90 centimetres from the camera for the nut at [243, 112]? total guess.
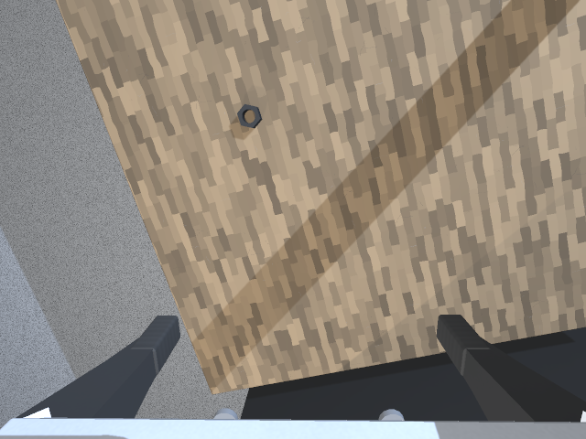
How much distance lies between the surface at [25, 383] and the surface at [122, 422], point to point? Close to 209.2 centimetres.
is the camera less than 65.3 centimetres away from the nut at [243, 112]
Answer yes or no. yes
